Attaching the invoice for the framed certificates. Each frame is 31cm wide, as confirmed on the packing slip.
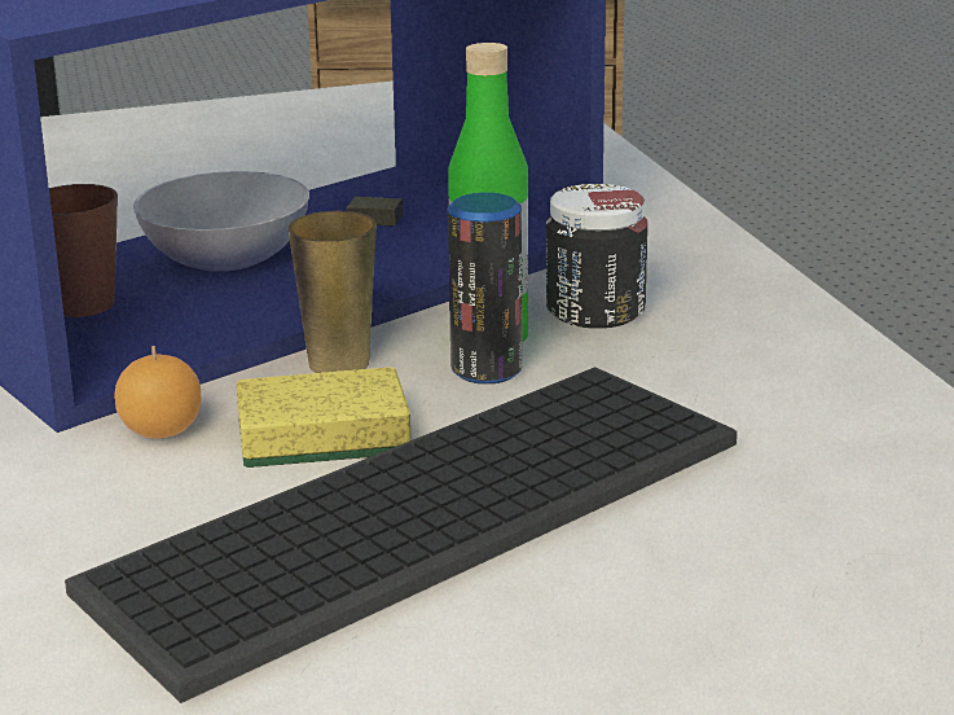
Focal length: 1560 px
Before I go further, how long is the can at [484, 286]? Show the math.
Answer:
Distance ≈ 113.1 cm
Edge pixels: (484, 193), (484, 384)
Size in the image = 384 − 193 = 191 px
True size = distance × size in the image / focal length = 113.1 × 191 / 1560 = 13.8 cm
